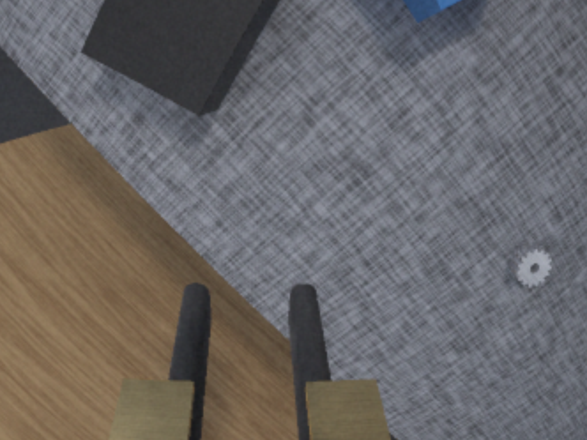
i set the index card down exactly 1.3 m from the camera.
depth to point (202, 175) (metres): 0.398
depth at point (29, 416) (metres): 0.463
